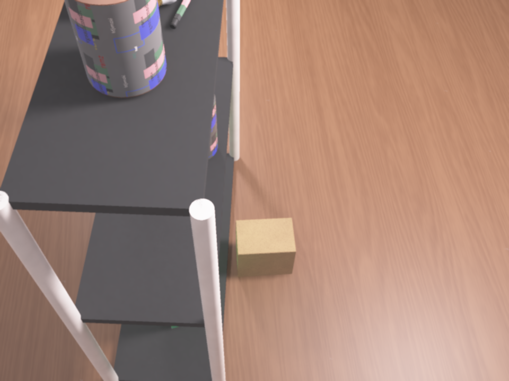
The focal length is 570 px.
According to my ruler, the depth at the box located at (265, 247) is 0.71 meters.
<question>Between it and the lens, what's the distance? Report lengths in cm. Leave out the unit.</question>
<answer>71</answer>
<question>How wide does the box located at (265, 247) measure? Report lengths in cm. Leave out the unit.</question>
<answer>7.4</answer>
